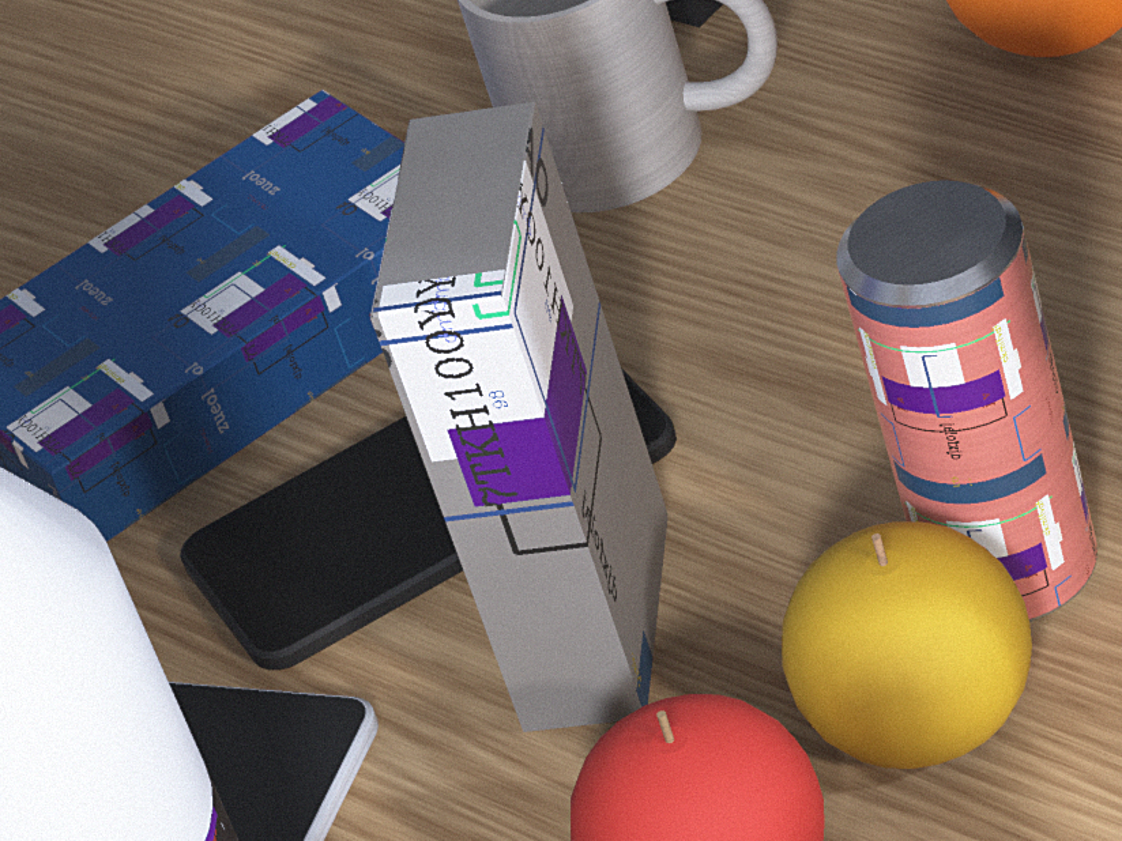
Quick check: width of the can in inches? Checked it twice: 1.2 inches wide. 1.2 inches
